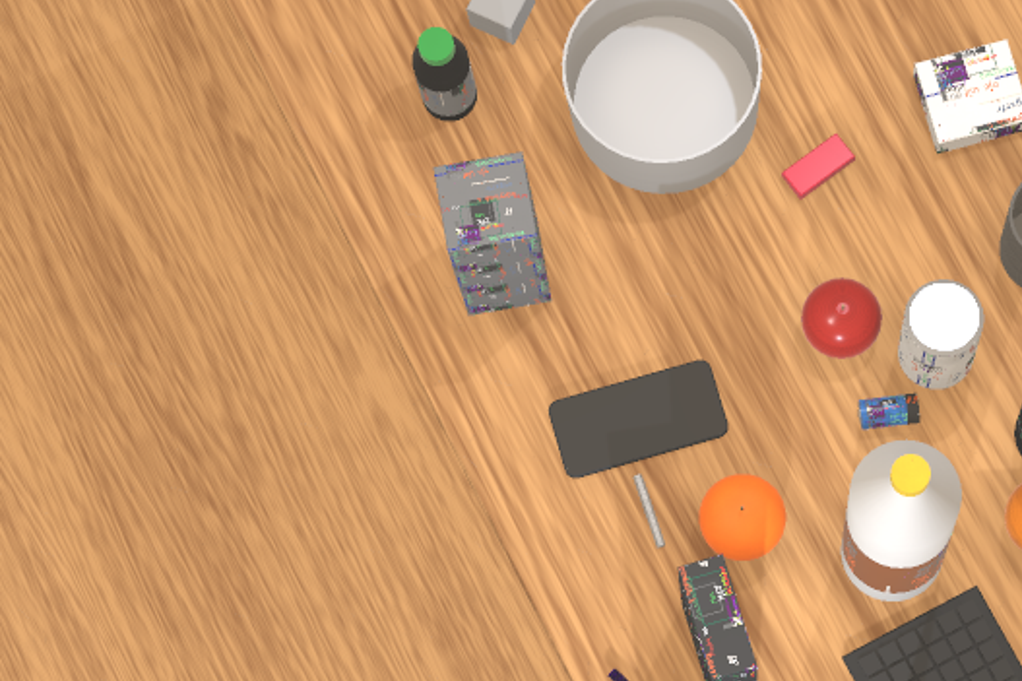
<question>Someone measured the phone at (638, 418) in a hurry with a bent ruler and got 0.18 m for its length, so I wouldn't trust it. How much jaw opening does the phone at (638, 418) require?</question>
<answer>0.07 m</answer>
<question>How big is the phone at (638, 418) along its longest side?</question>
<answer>0.14 m</answer>
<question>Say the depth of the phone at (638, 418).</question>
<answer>2.73 m</answer>
